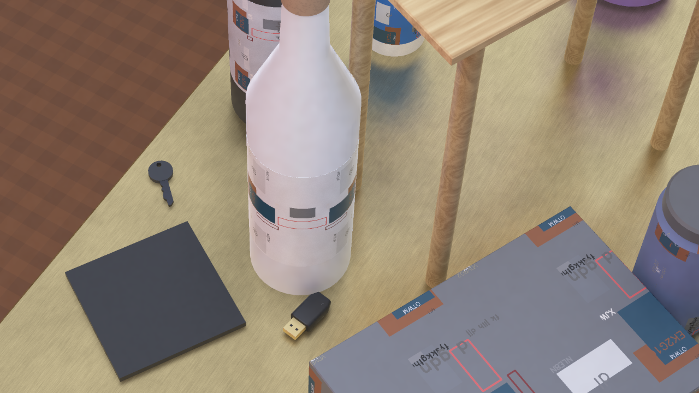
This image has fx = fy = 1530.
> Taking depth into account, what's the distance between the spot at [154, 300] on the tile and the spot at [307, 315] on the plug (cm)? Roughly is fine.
11 cm
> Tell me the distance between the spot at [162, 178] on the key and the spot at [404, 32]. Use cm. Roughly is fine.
23 cm
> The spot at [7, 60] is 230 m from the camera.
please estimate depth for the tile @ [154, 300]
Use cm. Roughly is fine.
112 cm
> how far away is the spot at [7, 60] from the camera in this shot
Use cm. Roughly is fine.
230 m can't be right. It looks like about 230 cm.
